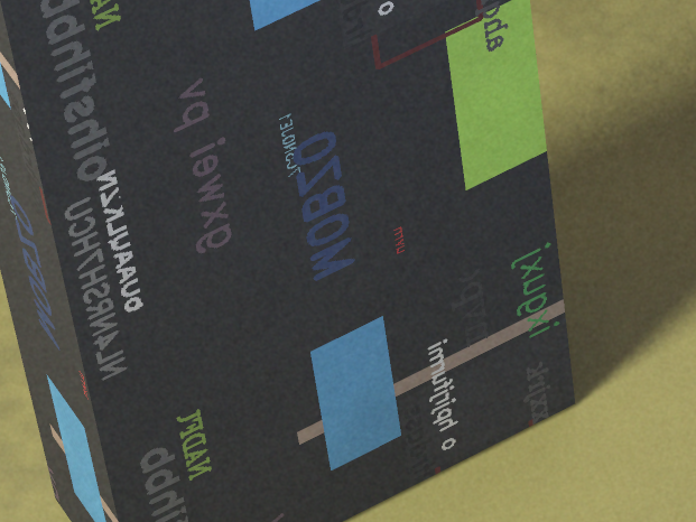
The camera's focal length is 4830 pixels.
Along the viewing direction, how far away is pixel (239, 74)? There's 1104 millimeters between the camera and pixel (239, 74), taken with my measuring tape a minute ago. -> 1104 millimeters
